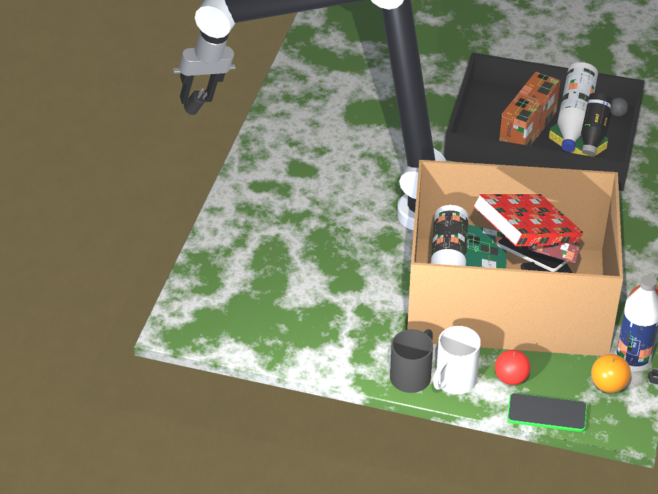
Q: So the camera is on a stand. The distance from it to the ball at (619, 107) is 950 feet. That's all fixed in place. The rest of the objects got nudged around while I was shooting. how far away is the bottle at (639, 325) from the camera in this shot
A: Around 10.3 feet.
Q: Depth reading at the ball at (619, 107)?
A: Roughly 12.3 feet. The 950 feet figure must have the wrong number or unit.
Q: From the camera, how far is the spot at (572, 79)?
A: Somewhere near 12.1 feet.
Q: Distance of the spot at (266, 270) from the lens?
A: Somewhere near 11.2 feet.
